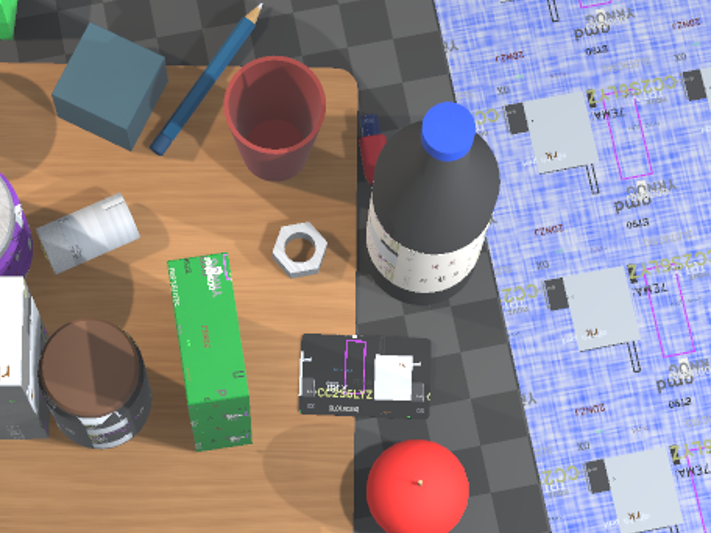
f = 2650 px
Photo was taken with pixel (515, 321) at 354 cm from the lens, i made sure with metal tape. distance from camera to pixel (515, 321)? That's 354 cm.
